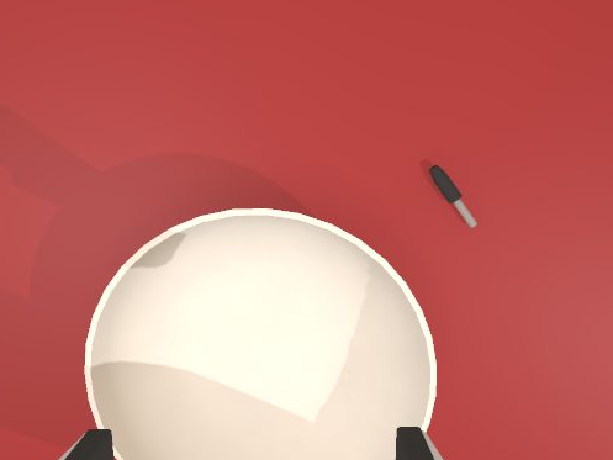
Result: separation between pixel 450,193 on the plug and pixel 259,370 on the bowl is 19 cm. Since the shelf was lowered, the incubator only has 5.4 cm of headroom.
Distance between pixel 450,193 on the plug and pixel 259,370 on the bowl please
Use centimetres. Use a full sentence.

Going straight from pixel 450,193 on the plug to pixel 259,370 on the bowl covers 19 cm.

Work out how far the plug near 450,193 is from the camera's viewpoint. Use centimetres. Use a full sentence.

The camera is separated from the plug near 450,193 by 31.6 cm.

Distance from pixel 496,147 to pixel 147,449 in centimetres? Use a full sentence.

The direct distance between pixel 147,449 and pixel 496,147 works out to 32.3 cm.

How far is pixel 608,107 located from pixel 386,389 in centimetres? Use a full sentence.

Between pixel 608,107 and pixel 386,389, the distance is 24.4 cm.

